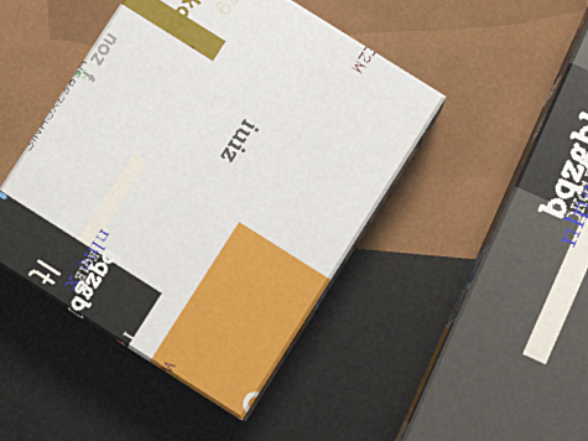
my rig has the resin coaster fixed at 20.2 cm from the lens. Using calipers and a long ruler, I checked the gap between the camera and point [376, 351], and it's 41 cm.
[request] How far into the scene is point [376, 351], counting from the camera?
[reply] 41 cm
